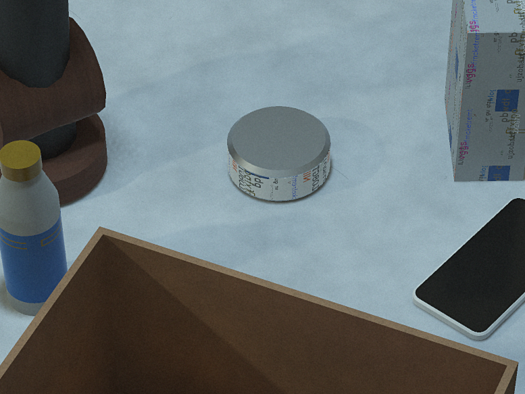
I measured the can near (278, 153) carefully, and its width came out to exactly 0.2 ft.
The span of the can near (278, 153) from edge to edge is 0.2 ft.
